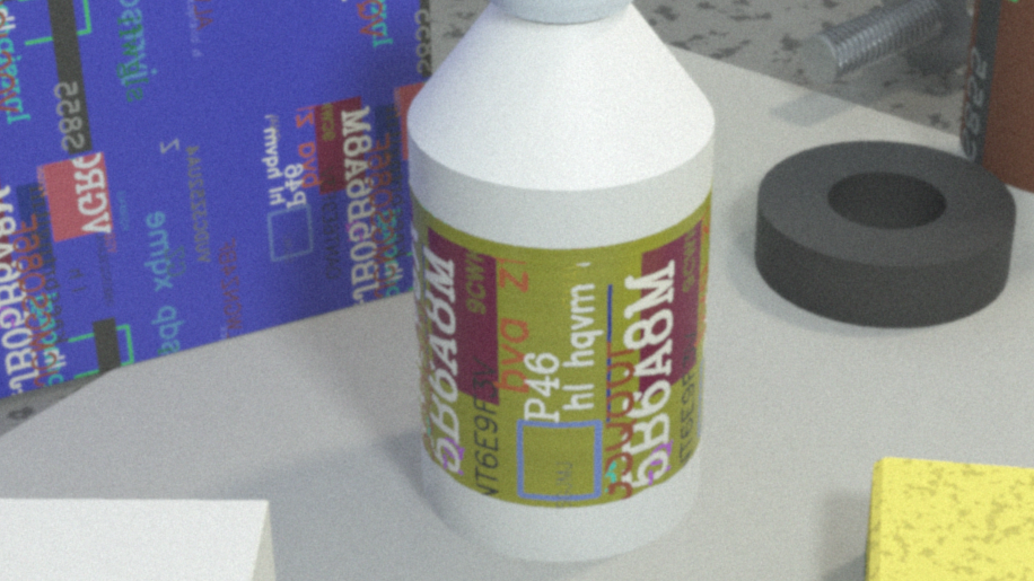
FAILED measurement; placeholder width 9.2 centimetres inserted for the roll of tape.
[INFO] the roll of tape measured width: 6.7 centimetres.
